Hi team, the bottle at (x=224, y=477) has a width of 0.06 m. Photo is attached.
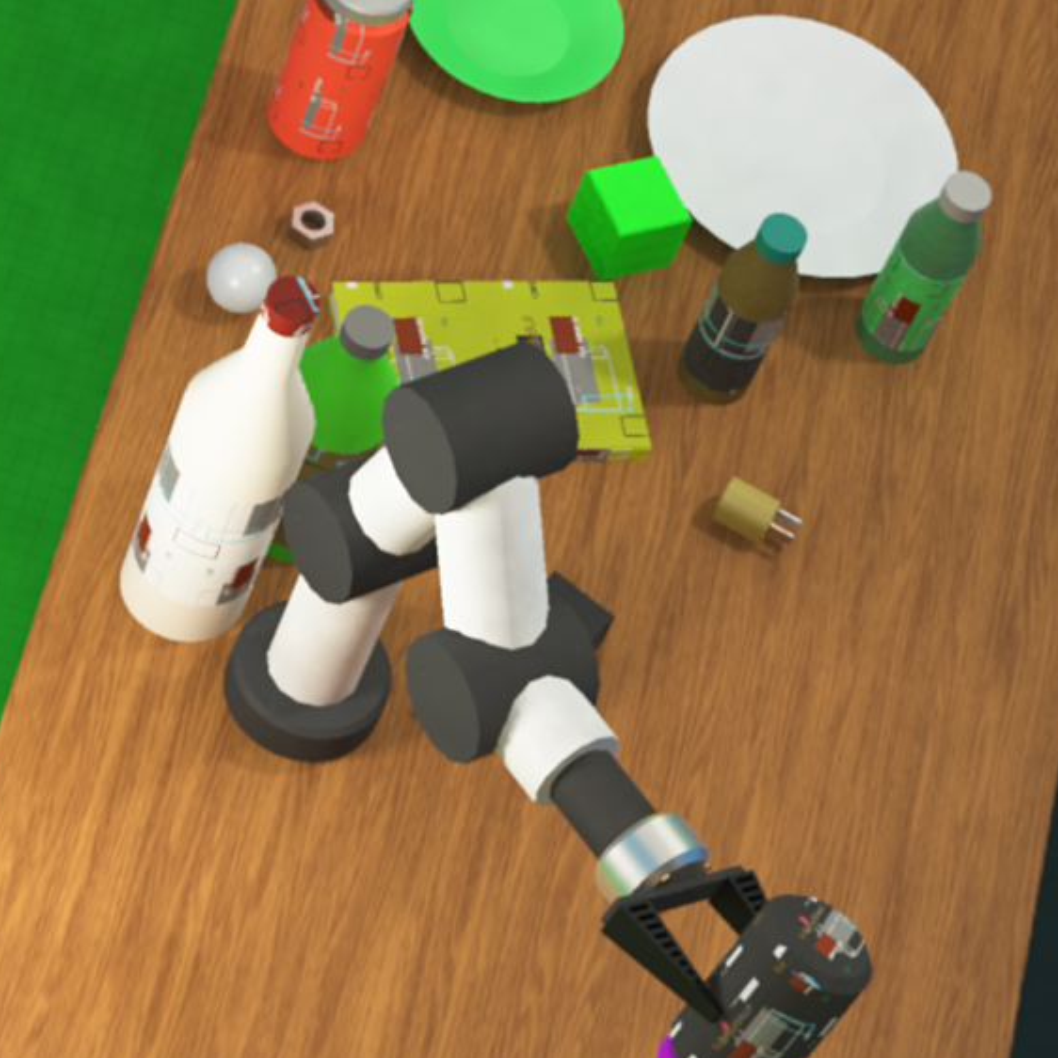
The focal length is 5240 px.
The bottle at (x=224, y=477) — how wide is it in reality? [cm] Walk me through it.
Actual size ~ 6.0 cm (from the question)
No estimate is needed, so the answer is 6.0 cm.
